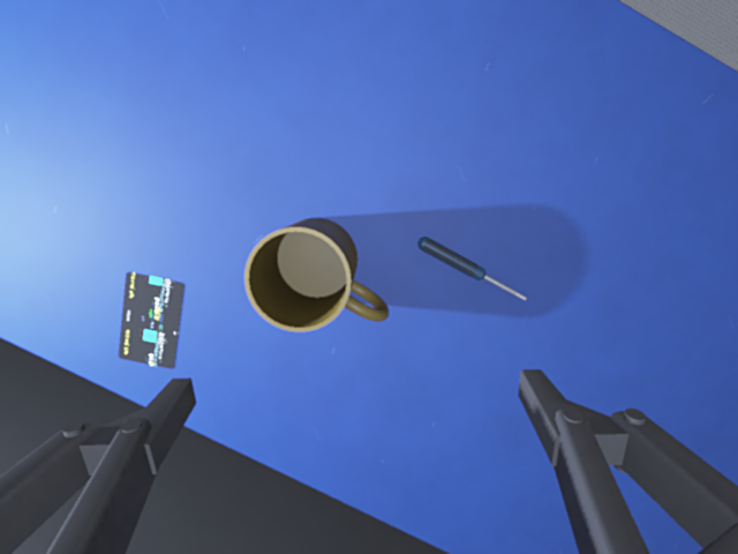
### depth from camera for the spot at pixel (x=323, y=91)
37.4 cm.

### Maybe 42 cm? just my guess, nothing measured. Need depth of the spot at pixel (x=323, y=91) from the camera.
37.4 cm.

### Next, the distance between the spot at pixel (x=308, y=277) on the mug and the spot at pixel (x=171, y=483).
56.4 cm.

